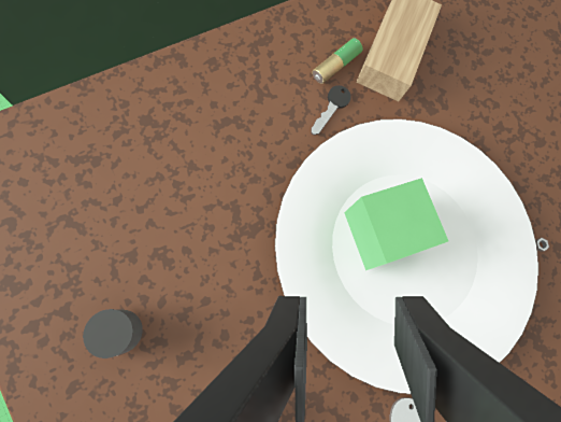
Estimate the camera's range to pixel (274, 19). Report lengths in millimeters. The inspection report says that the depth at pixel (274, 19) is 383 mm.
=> 383 mm
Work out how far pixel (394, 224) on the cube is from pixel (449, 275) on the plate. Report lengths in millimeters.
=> 84 mm
